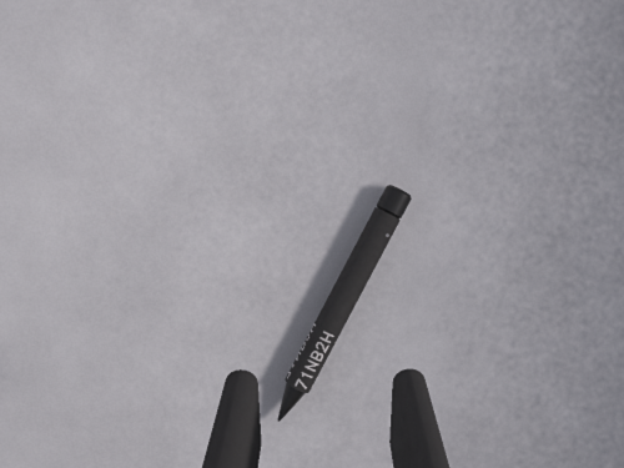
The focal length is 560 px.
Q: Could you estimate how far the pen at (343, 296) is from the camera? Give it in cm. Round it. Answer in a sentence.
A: The pen at (343, 296) sits about 21 centimetres away.
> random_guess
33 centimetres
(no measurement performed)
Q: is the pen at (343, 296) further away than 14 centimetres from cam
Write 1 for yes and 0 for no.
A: 1
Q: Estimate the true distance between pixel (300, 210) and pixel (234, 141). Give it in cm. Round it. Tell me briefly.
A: About 4 centimetres.
